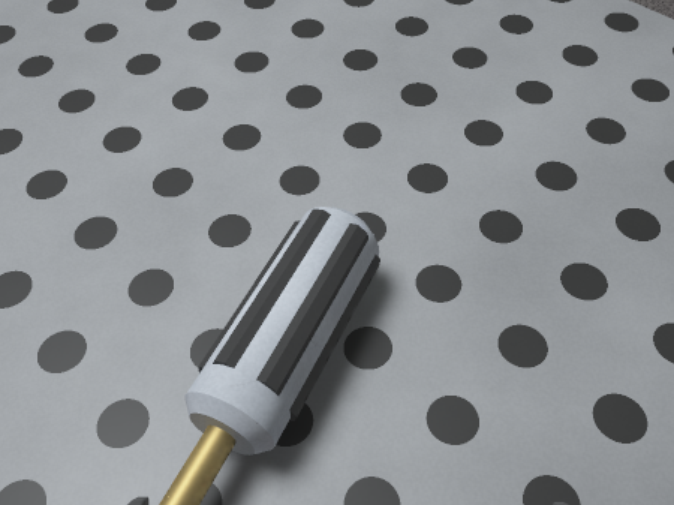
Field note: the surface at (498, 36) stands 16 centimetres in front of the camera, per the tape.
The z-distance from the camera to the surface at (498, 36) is 16 centimetres.
